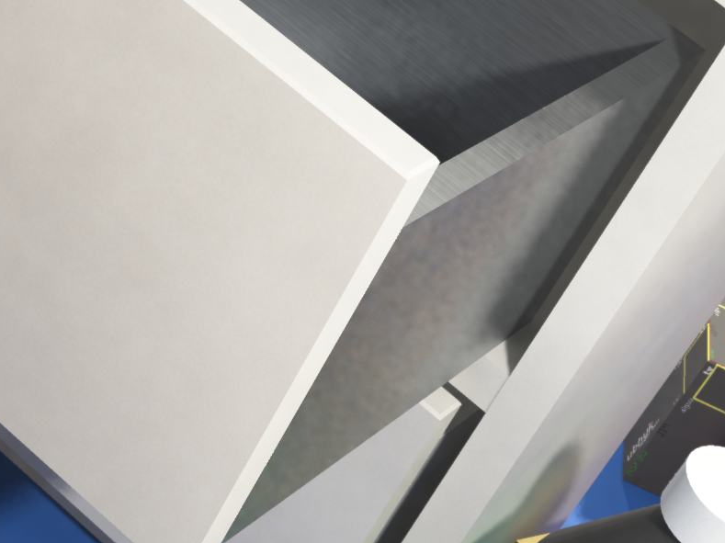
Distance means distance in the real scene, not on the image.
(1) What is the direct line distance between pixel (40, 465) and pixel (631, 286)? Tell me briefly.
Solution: The distance is about 211 mm.
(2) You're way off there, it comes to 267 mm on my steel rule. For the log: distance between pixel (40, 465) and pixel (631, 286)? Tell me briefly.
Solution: It's 267 mm, as stated.
